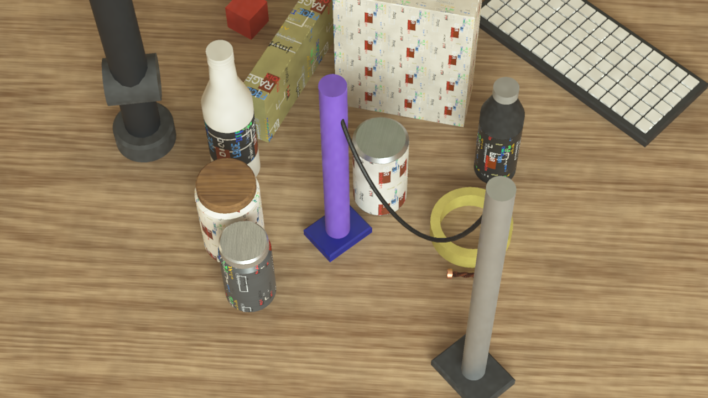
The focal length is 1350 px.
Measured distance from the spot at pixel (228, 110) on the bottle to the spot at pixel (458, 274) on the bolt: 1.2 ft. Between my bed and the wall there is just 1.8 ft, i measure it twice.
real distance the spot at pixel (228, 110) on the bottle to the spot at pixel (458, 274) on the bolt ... 1.2 ft
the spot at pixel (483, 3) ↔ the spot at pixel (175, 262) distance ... 2 ft
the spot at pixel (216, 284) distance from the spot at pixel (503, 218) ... 1.8 ft
